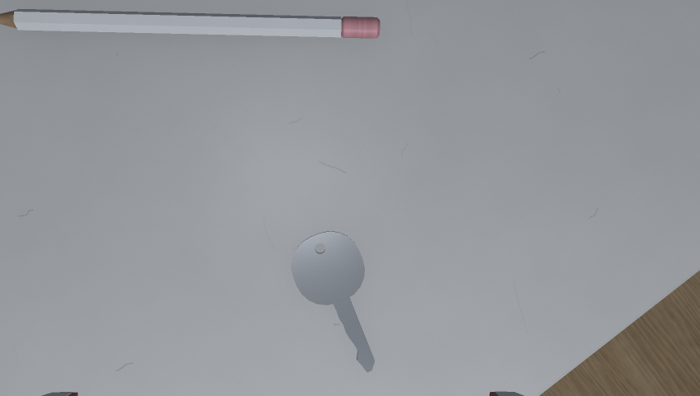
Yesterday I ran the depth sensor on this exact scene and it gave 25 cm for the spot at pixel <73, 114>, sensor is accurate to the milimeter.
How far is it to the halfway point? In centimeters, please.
12.5 cm
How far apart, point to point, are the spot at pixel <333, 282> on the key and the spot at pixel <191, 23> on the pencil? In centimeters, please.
~11.3 cm
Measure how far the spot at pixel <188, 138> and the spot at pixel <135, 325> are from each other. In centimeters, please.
~7.5 cm
